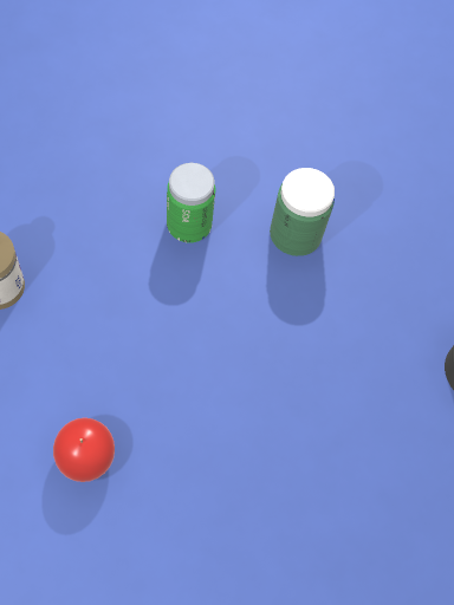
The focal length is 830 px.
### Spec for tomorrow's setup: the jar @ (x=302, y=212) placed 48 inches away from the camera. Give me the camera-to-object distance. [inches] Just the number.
40.2

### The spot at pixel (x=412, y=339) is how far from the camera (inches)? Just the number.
42.8

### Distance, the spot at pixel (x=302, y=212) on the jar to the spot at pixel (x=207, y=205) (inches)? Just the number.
4.6

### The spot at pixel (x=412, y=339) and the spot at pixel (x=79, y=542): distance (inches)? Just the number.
18.6

